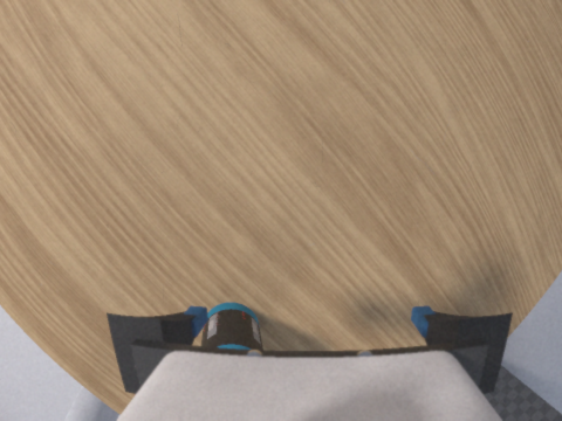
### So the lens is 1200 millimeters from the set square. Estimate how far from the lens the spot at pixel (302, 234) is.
312 millimeters

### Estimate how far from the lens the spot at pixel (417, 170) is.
317 millimeters

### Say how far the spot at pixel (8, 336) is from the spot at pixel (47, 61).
1269 millimeters

